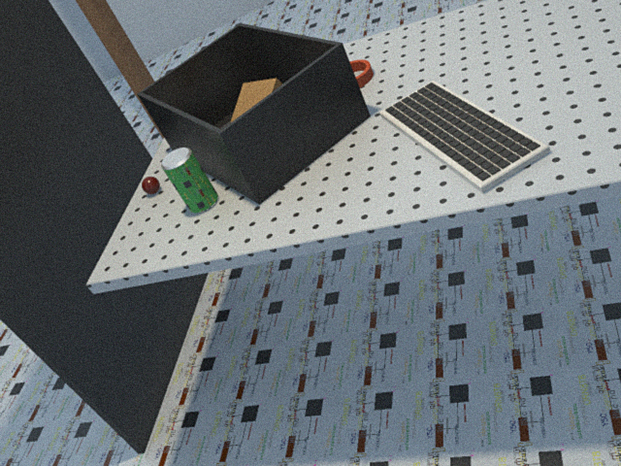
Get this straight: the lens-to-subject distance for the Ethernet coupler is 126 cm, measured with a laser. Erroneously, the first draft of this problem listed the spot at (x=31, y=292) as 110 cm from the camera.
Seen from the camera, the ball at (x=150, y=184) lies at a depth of 143 cm.
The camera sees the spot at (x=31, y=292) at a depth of 146 cm.
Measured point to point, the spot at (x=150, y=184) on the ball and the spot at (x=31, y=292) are 37 cm apart.
